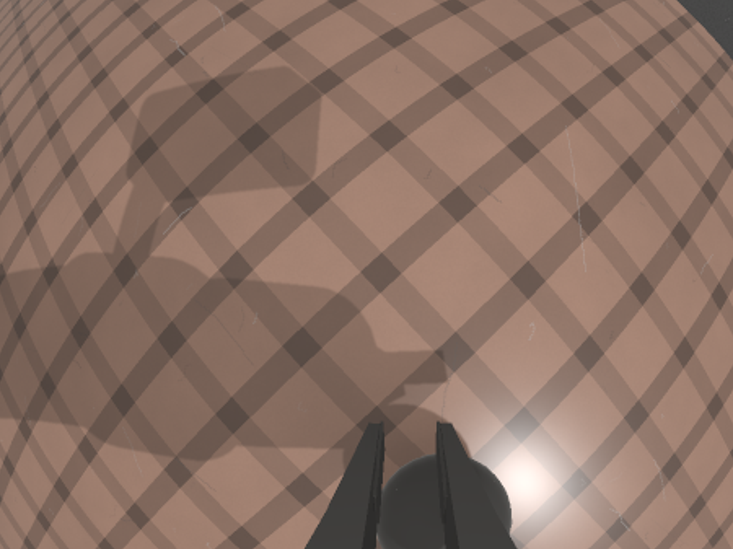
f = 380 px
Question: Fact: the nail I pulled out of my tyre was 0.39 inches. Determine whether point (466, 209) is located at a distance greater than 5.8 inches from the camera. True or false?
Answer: false

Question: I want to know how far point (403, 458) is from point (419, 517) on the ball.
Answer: 1.4 inches

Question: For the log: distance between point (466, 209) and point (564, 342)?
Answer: 2.2 inches

